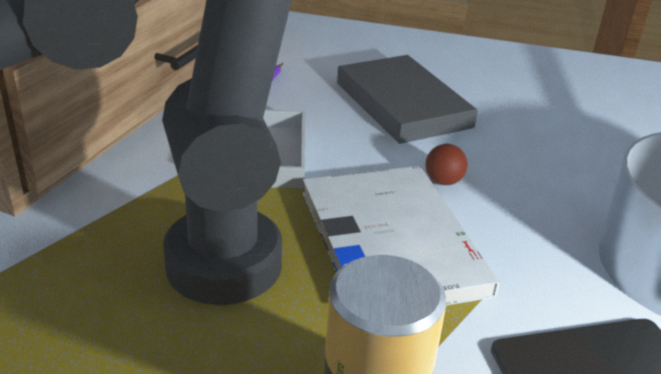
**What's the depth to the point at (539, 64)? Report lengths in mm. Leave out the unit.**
1028

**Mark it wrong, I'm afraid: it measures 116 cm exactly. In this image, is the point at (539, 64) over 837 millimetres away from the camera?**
Yep

